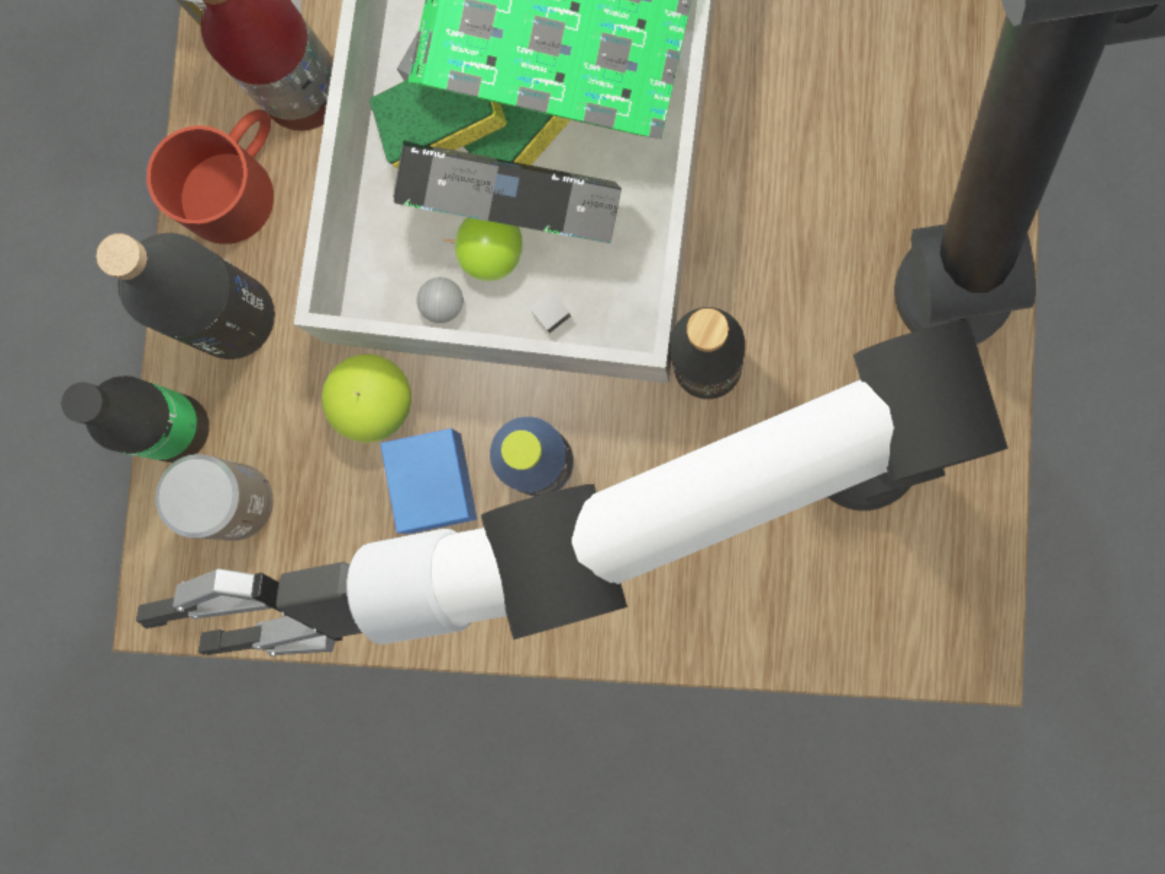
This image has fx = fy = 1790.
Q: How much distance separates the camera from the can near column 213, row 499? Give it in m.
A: Looks like 1.41m.
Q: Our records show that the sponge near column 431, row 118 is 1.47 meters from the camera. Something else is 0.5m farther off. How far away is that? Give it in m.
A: It works out to 1.97m.
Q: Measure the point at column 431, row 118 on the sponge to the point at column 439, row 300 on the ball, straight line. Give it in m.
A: I get 0.16m.
